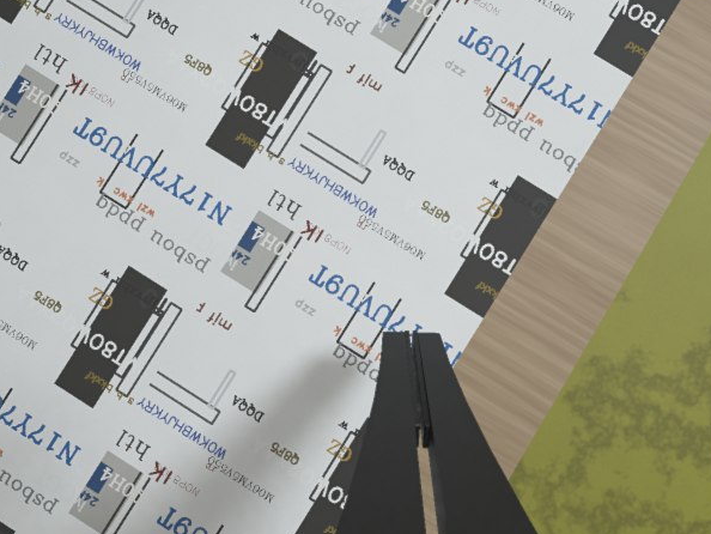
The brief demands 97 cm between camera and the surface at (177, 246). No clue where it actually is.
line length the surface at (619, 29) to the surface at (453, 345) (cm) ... 11.3
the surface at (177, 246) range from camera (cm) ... 15.4
